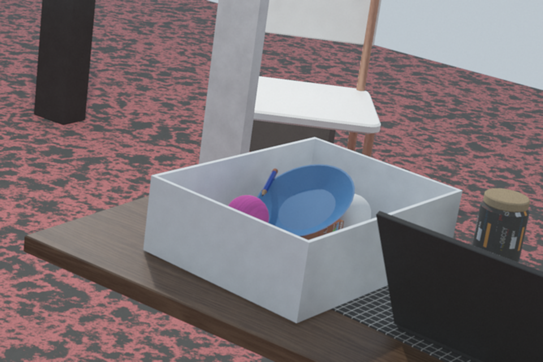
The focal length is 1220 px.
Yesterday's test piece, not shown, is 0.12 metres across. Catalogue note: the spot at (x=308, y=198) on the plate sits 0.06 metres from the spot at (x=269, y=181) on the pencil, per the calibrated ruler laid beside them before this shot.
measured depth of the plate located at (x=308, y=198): 1.72 metres.
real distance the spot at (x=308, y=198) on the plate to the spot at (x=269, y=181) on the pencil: 0.06 metres.
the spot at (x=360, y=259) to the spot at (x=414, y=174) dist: 0.25 metres.
